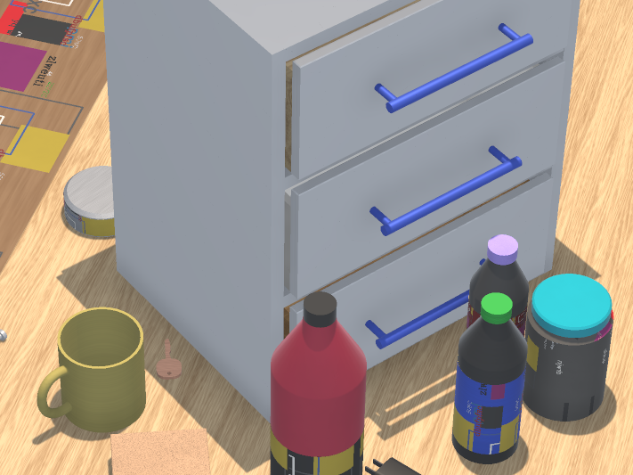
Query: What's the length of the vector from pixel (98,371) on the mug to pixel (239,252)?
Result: 0.19 m.
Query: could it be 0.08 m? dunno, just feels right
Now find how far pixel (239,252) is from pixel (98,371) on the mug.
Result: 0.19 m.
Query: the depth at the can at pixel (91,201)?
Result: 2.88 m.
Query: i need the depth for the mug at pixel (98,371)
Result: 2.62 m.
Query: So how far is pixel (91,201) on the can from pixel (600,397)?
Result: 0.6 m.
